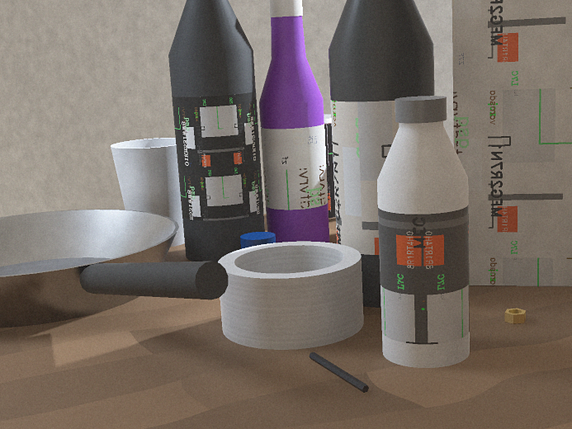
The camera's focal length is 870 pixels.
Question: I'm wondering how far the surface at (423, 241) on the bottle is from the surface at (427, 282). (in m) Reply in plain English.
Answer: roughly 0.025 m

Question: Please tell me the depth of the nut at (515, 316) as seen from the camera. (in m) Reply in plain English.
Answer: About 0.58 m from the camera.

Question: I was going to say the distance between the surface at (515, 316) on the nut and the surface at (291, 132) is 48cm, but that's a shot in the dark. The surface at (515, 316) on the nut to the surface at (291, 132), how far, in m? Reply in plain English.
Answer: It's about 0.295 m.

